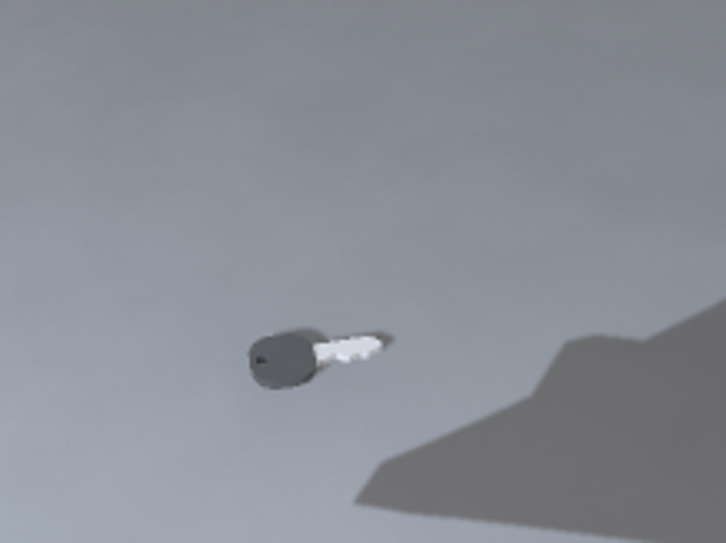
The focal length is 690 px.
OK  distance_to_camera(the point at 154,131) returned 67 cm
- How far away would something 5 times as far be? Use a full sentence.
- It works out to 335 cm.
